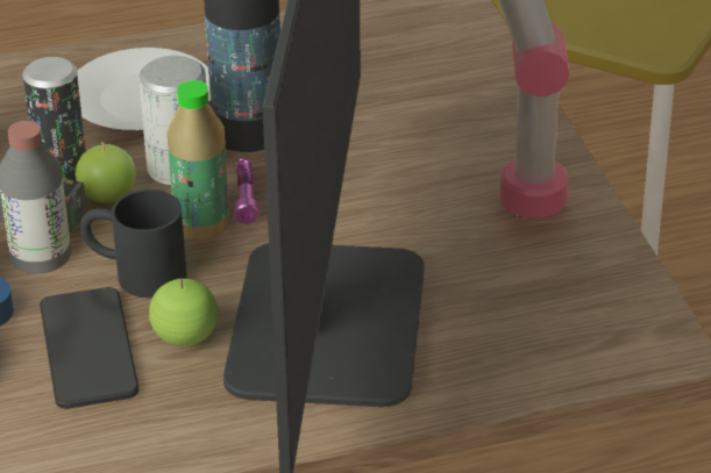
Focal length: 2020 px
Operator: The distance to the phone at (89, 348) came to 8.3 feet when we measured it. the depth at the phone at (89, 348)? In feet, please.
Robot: The camera is 8.3 feet from the phone at (89, 348).
